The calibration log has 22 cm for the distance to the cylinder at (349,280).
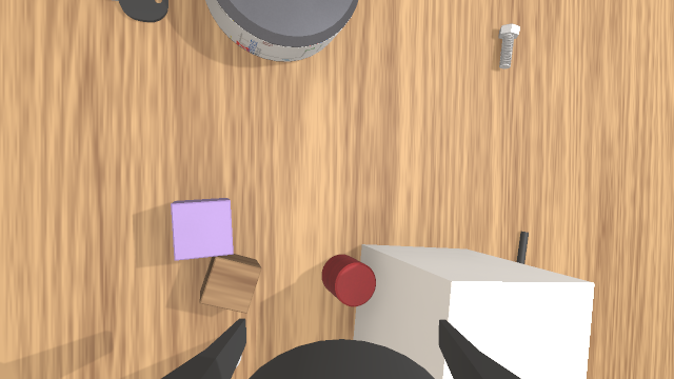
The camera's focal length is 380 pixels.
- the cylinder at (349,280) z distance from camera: 22 cm
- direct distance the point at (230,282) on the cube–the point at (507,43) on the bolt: 25.3 cm
